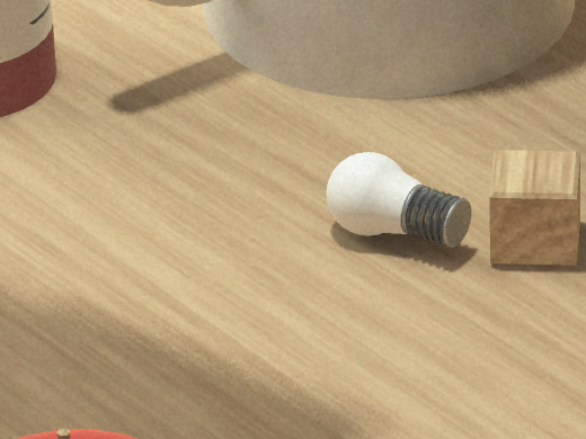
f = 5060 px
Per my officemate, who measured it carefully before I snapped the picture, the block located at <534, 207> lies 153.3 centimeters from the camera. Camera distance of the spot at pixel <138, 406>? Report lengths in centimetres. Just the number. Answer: 149
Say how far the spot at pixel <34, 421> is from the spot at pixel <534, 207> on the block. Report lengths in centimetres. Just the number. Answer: 16.9
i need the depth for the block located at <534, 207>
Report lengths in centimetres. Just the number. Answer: 153.3
